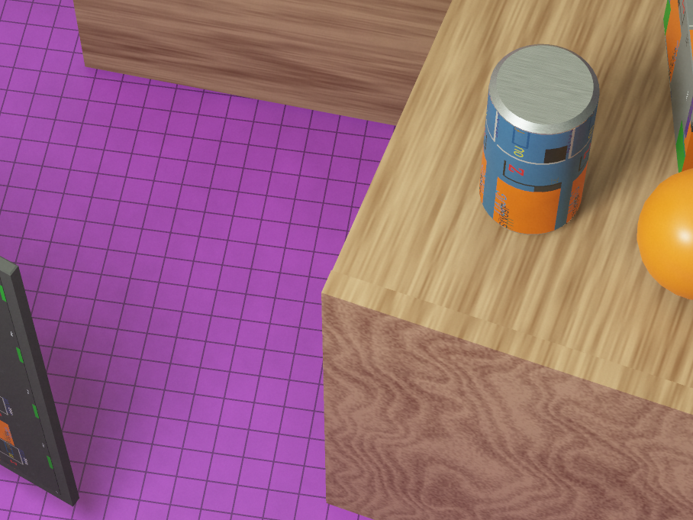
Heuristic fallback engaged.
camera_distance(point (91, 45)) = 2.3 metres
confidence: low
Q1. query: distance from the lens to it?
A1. 1.77 metres

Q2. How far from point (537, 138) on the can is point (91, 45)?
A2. 0.63 metres

